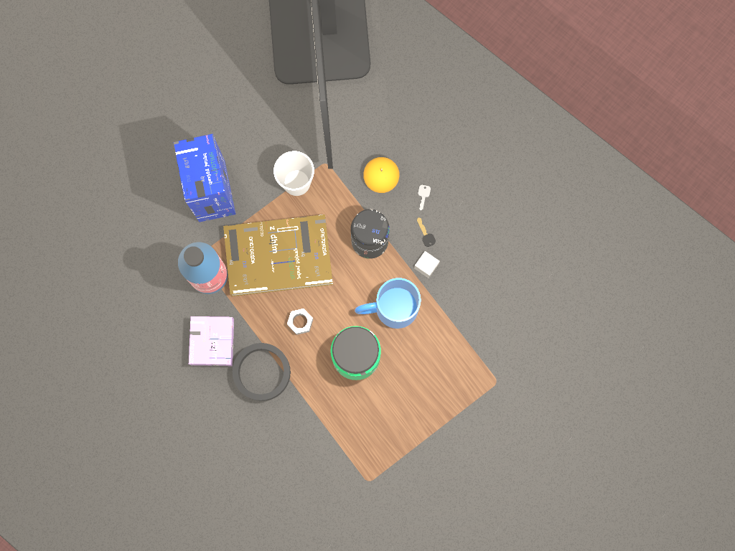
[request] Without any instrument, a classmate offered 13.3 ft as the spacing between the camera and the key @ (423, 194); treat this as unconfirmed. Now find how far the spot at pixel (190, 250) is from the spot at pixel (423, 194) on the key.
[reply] Approx. 1.4 ft.
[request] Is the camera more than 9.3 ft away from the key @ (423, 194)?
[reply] No.
